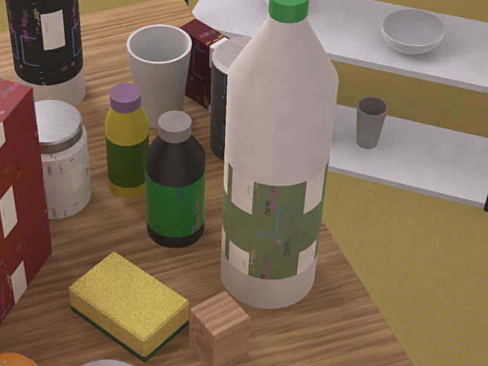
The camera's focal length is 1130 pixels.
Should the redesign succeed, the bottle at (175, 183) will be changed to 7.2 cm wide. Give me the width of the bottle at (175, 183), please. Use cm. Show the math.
Distance: about 104.3 cm
Edge pixels: (145, 179), (204, 179)
Span in the image = 204 - 145 = 59 px
Physical span = distance * span in the image / focal length = 104.3 * 59 / 1130 = 5.4 cm
